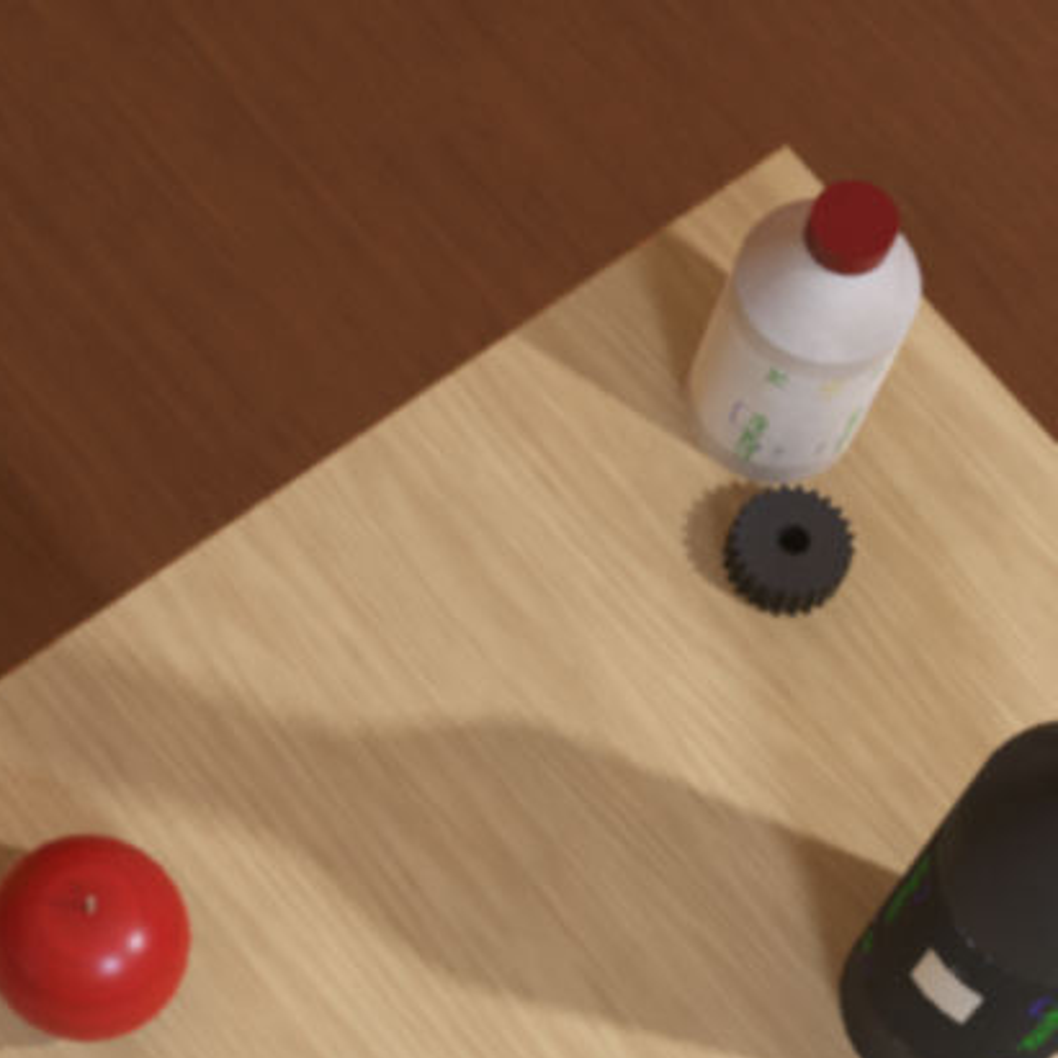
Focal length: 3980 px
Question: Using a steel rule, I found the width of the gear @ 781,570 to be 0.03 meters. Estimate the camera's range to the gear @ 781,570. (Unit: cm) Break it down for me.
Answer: Physical span = 3.0 cm (as stated)
Edges: (735, 518), (841, 582)
Span in the image = √((841 − 735)² + (582 − 518)²) = 124 px
Depth = focal length × physical span ÷ span in the image = 3980 × 3.0 ÷ 124 = 96.3 cm
